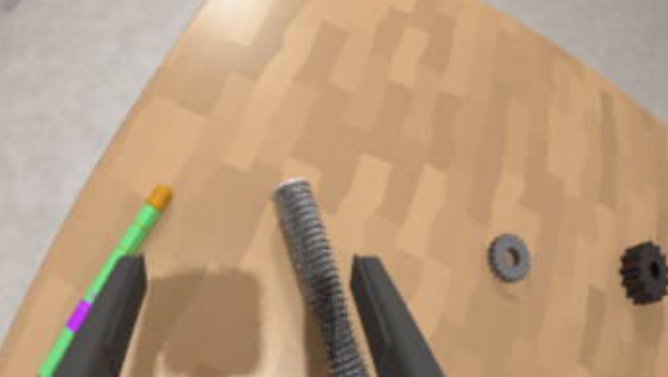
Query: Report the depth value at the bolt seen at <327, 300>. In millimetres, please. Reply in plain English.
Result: The bolt seen at <327, 300> is at a depth of 204 millimetres.
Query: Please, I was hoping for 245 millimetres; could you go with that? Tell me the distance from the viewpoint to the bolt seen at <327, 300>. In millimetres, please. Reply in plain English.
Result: The z-distance from the camera to the bolt seen at <327, 300> is 204 millimetres.
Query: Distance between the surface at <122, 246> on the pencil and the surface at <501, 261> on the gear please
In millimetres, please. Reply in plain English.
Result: The Euclidean distance from the surface at <122, 246> on the pencil to the surface at <501, 261> on the gear measures 205 millimetres.
